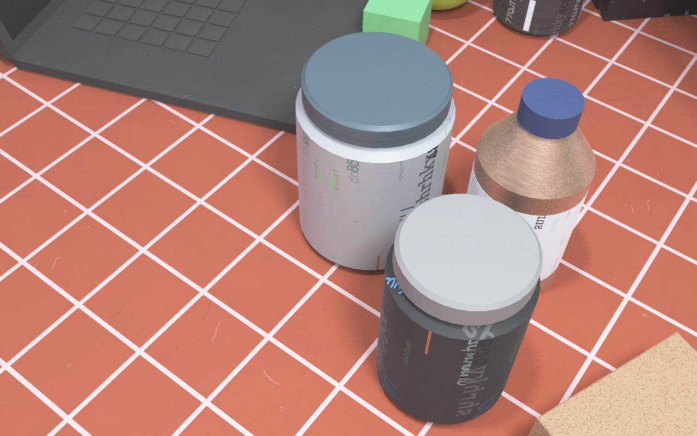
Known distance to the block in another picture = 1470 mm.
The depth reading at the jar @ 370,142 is 374 mm.
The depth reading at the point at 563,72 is 579 mm.
